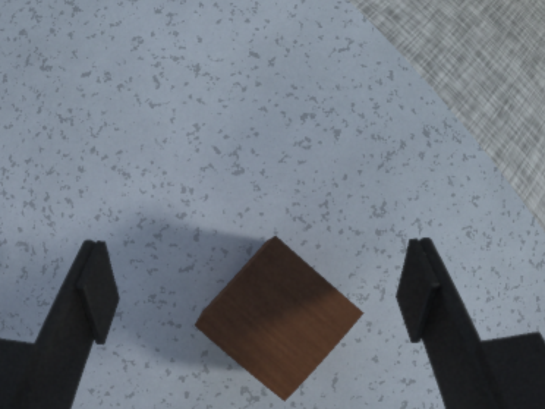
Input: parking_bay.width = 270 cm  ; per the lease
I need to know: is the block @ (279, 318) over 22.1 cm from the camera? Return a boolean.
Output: False
